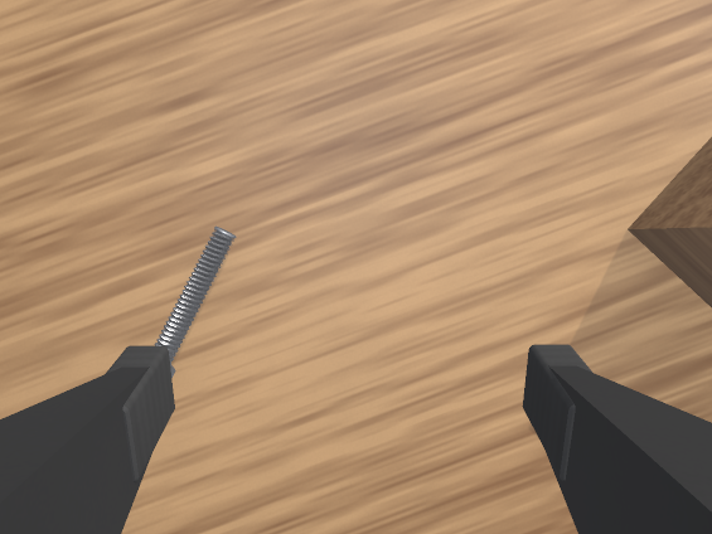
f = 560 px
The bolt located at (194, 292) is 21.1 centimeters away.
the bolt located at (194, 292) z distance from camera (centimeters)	21.1
